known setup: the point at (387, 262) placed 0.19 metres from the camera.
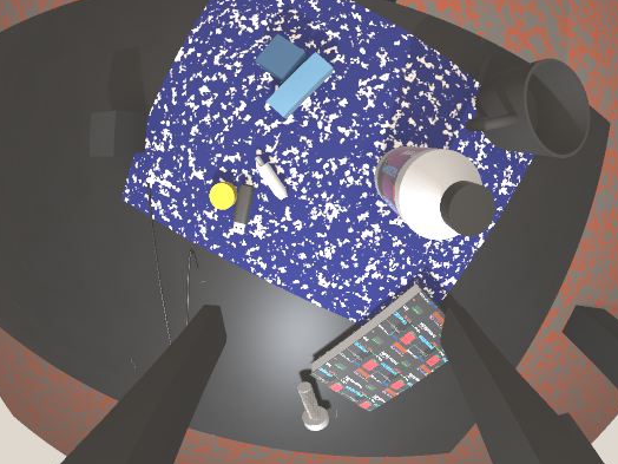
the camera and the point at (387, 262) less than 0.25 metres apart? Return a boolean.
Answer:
true
